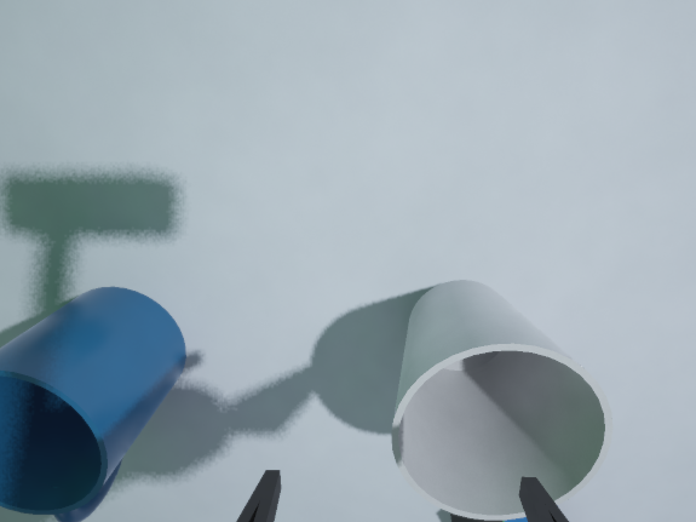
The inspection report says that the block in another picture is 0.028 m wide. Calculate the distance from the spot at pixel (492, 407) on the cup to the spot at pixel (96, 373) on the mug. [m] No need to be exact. Just about 0.21 m.
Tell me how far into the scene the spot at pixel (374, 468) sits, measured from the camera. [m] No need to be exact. Depth: 0.32 m.
